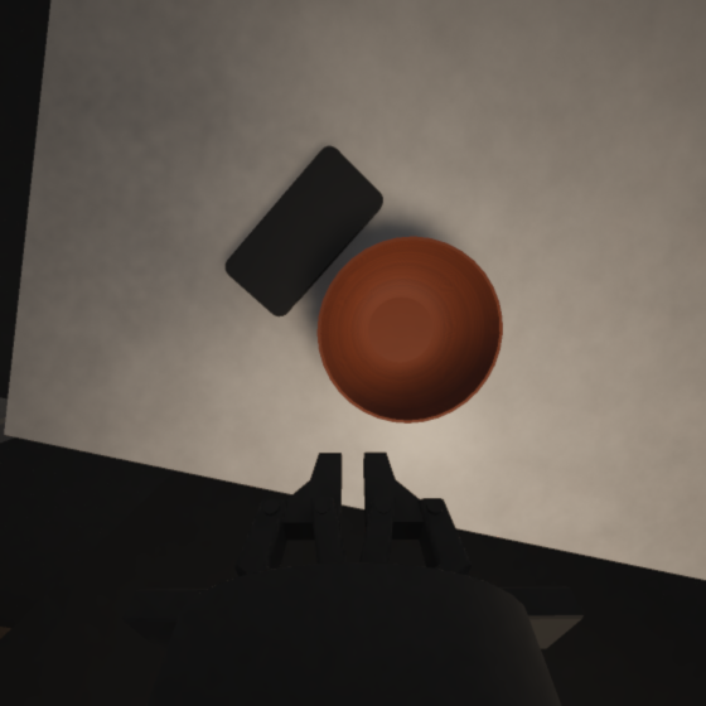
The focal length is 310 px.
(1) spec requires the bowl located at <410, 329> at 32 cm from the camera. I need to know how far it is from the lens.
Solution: 33 cm
